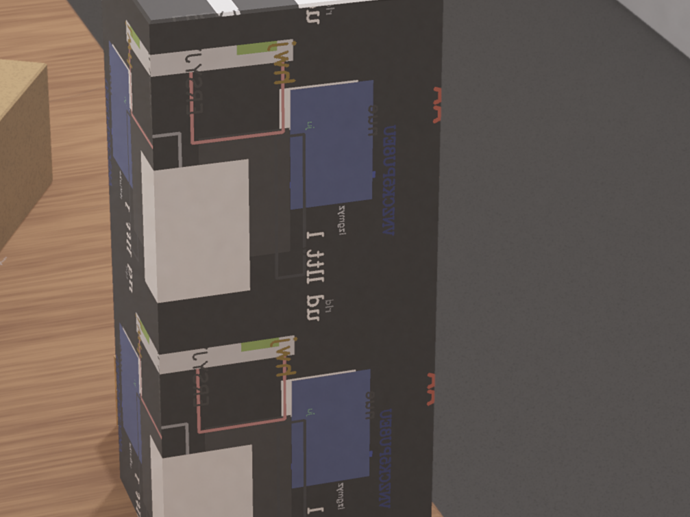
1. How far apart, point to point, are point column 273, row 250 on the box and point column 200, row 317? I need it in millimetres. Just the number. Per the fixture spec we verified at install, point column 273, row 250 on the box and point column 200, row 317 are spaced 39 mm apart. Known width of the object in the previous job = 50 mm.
39
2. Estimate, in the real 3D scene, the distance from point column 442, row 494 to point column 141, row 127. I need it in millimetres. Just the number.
1918
